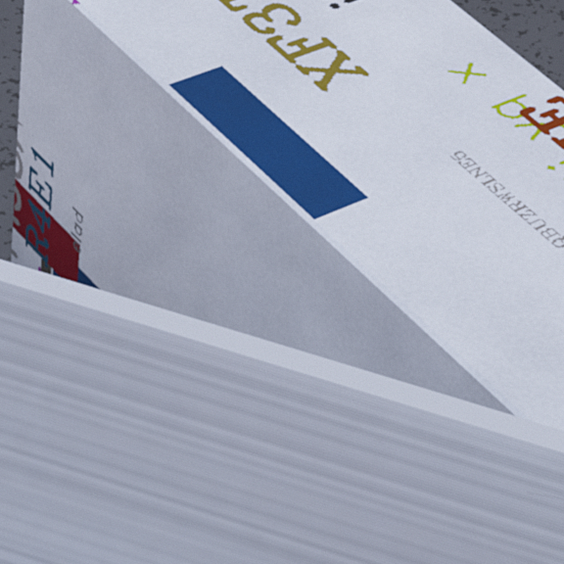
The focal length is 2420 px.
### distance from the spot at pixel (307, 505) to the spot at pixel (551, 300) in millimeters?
60

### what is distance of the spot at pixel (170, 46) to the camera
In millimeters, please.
453

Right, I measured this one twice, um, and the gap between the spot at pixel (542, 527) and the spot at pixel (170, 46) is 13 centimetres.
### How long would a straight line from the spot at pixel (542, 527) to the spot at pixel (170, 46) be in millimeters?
130

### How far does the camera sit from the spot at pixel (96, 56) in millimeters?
453

